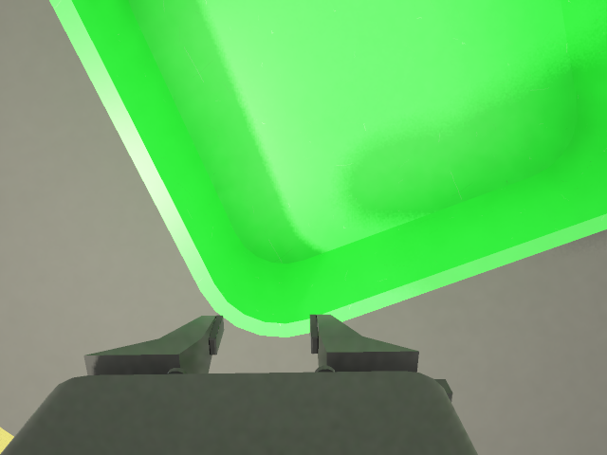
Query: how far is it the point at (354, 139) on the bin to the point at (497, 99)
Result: 3.5 inches
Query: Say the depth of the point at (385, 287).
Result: 7.8 inches
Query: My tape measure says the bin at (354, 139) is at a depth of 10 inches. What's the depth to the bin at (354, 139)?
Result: 10 inches
